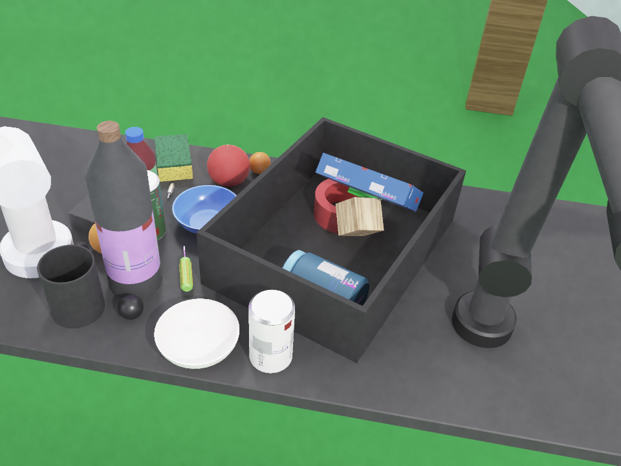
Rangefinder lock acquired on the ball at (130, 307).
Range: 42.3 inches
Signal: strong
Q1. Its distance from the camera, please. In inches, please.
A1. 42.3 inches

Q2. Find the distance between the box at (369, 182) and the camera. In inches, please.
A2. ~44.9 inches

